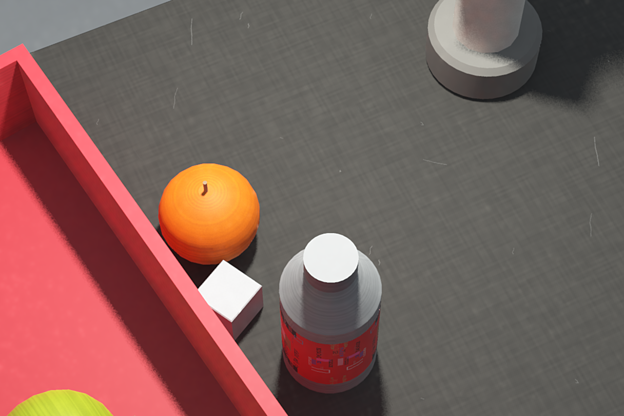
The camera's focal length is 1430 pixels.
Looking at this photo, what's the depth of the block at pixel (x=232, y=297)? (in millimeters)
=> About 869 millimeters
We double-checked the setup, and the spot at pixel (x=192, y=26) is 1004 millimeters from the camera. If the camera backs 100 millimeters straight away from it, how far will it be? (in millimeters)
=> 1104 millimeters
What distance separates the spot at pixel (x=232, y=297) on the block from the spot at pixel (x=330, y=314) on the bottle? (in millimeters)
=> About 100 millimeters
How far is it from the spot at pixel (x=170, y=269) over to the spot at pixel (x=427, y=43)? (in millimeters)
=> About 260 millimeters
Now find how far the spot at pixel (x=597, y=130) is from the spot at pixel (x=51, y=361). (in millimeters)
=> About 390 millimeters
